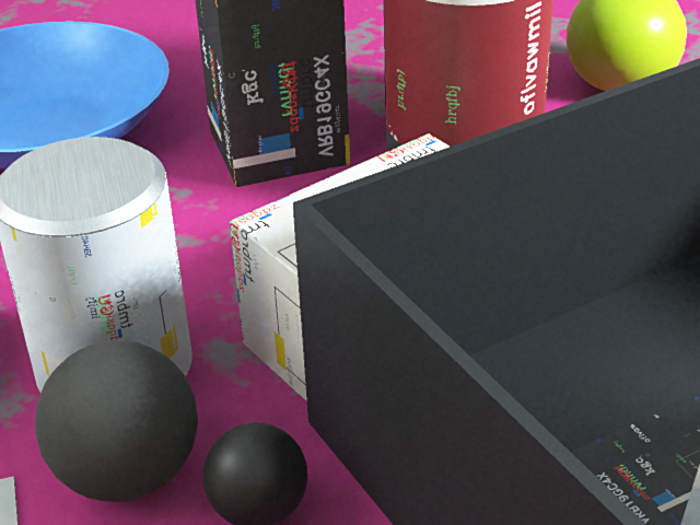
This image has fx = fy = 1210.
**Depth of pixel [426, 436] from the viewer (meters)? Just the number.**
0.439

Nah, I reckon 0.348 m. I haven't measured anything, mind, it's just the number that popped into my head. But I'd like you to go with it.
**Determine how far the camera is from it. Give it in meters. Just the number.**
0.439

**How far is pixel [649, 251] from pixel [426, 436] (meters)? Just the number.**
0.22

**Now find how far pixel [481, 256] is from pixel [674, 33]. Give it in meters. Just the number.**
0.276

